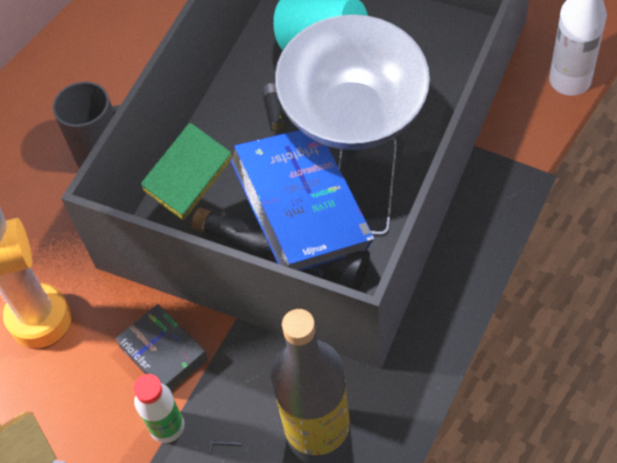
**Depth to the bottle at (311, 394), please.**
1095 millimetres

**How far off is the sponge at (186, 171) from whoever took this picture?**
1321 millimetres

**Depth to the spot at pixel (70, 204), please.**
1284 millimetres

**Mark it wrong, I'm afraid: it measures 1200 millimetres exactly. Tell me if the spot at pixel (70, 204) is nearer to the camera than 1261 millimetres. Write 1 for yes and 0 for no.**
1

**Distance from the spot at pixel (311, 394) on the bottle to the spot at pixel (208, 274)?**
240 millimetres

